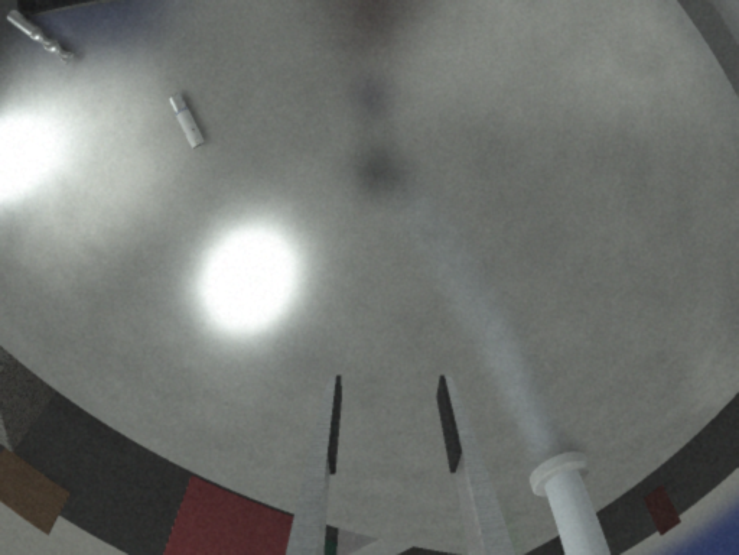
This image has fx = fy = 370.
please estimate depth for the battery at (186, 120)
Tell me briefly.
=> Depth: 23.4 cm.
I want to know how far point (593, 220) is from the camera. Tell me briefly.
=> Looks like 27.6 cm.
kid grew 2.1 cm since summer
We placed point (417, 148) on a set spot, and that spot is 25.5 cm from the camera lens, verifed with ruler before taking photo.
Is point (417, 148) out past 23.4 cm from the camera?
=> yep
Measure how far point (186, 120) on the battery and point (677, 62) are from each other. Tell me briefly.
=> I get 40.5 cm.
